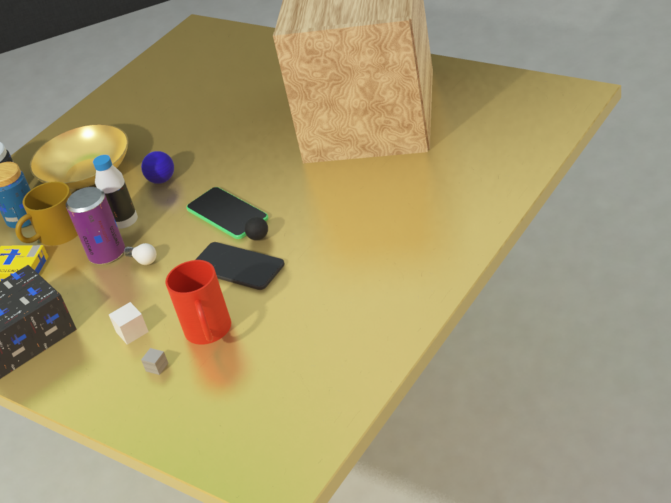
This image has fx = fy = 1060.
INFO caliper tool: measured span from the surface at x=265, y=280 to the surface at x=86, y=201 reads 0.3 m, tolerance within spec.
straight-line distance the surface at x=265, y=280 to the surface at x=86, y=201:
0.3 m
